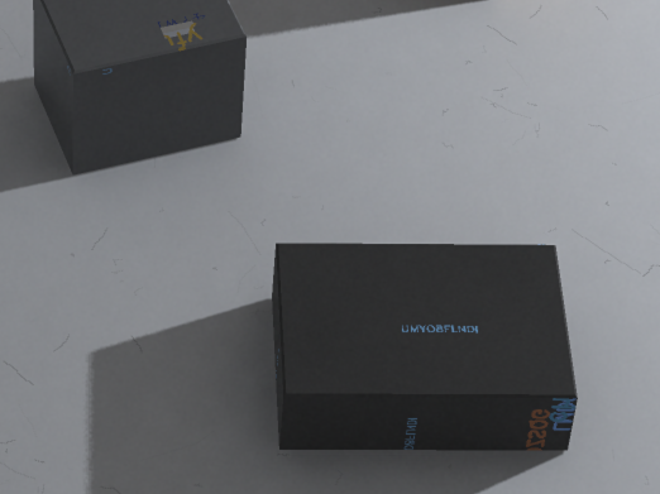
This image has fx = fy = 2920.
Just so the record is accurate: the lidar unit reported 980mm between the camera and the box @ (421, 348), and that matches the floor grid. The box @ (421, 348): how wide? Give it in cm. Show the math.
Depth ≈ 98.0 cm, as given
Edge pixels: (274, 346), (569, 347)
Size in pixels = sqrt((569 - 274)^2 + (347 - 346)^2) = 295 px
Actual size = depth * size in pixels / focal length = 98.0 * 295 / 2920 = 9.9 cm
